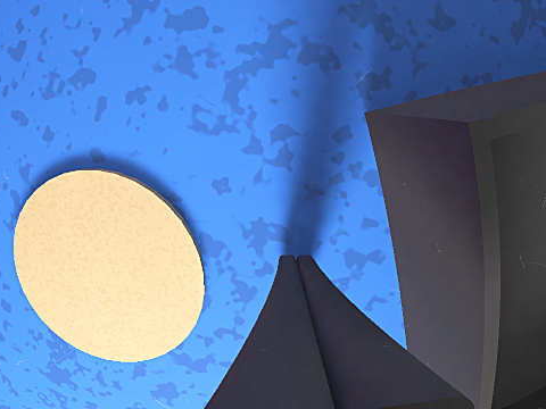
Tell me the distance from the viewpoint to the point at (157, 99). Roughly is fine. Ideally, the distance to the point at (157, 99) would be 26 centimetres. about 13 centimetres
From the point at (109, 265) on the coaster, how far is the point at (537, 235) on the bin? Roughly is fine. about 20 centimetres
